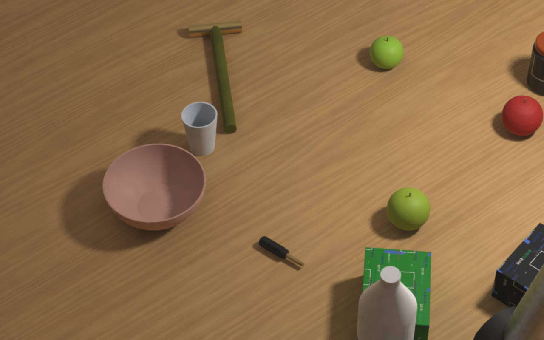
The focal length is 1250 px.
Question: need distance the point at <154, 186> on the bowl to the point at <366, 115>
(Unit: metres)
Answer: 0.44

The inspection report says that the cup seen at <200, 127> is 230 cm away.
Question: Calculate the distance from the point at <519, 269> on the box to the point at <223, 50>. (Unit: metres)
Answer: 0.79

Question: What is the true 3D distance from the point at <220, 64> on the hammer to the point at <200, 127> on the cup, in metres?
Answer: 0.24

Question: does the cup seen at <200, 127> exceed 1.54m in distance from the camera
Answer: Yes.

